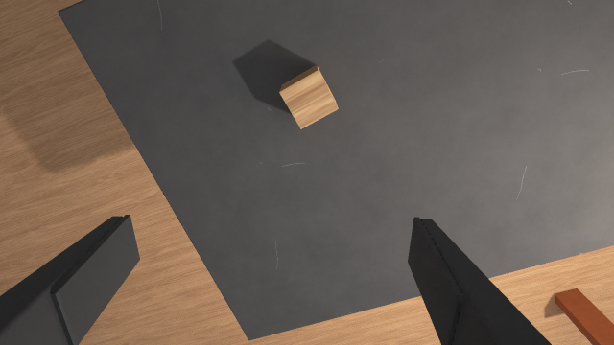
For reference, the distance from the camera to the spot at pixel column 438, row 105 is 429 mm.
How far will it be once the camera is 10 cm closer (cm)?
32.9 cm
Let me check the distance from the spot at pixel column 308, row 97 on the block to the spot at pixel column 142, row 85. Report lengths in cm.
20.5 cm
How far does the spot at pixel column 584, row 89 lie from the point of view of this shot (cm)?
42.1 cm
